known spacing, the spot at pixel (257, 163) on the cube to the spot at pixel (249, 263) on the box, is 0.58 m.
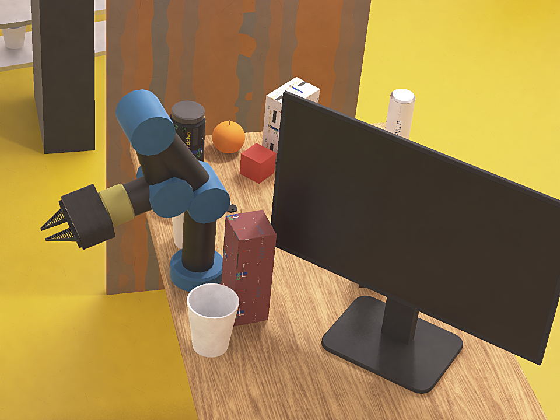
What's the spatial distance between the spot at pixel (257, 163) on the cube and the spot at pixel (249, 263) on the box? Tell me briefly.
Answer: It's 0.58 m.
